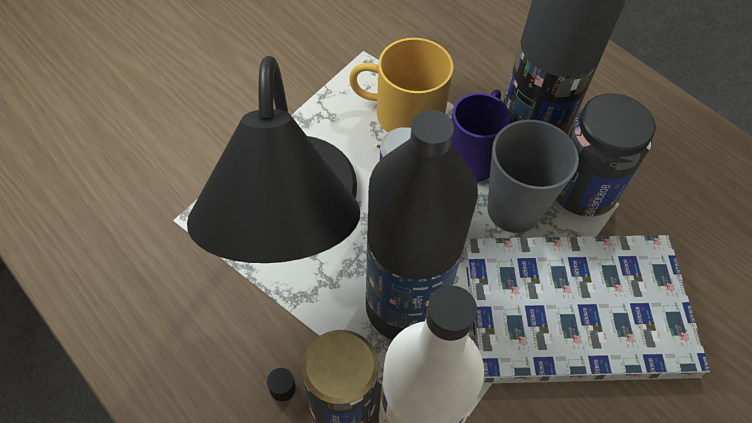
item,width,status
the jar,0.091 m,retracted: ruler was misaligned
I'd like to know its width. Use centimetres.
8.2 centimeters

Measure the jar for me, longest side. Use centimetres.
14.7 centimeters

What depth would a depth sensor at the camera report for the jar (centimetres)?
69.5 centimeters

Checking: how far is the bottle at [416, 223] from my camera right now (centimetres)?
50.8 centimeters

